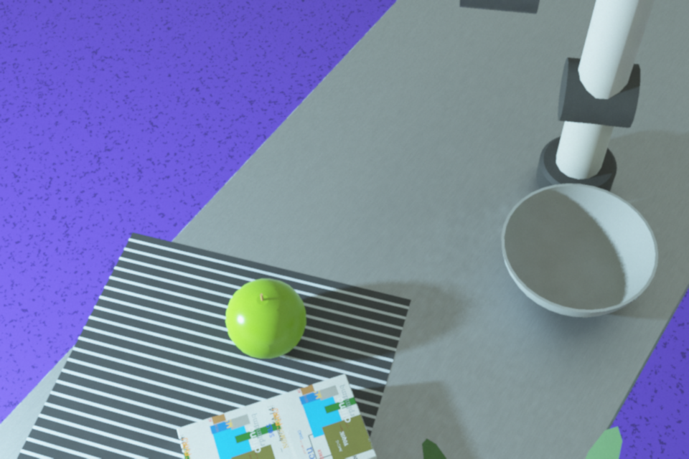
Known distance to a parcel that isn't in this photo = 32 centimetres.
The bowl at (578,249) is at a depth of 103 centimetres.
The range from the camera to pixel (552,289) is 100 centimetres.
